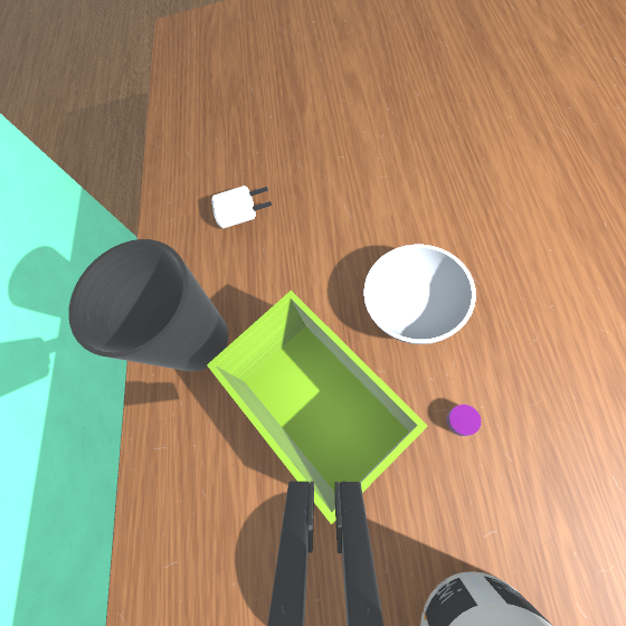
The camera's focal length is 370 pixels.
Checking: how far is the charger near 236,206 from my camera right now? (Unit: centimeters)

34.9

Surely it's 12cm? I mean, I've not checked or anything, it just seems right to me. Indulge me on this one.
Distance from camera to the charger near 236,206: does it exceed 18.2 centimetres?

yes

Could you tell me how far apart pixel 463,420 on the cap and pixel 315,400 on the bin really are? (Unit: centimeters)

10.9

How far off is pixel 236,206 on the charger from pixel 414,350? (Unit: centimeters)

21.1

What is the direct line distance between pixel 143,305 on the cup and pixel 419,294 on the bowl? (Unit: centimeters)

22.8

